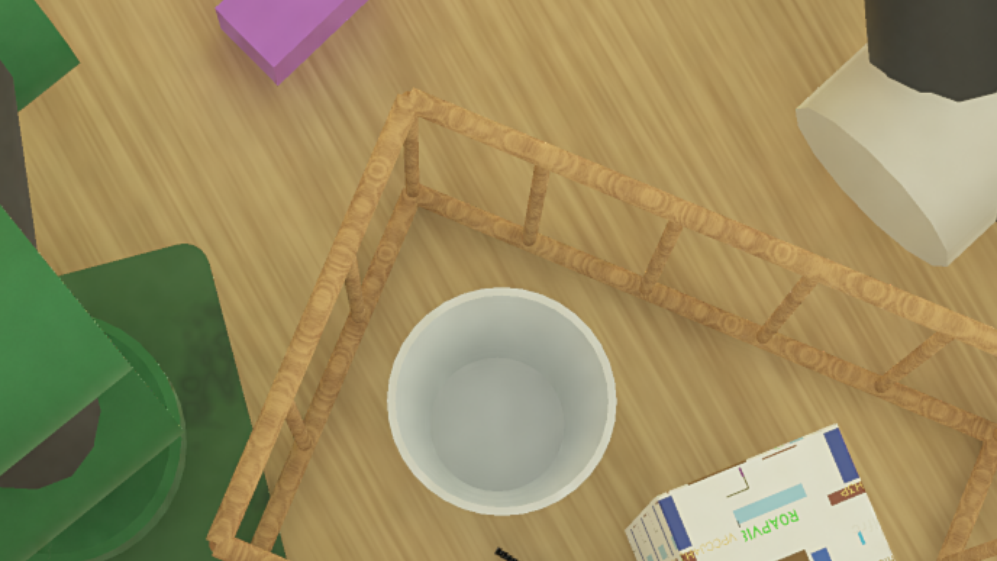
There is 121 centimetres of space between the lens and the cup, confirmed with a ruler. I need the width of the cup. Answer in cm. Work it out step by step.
Depth = 121.0 cm (given)
Endpoints: (421, 320), (582, 481)
Apparent size = √((582 - 421)² + (481 - 320)²) = 228 px
Focal length ≈ 3190 px
Physical size = depth · apparent size / focal length = 121.0 · 228 / 3190 = 8.6 cm
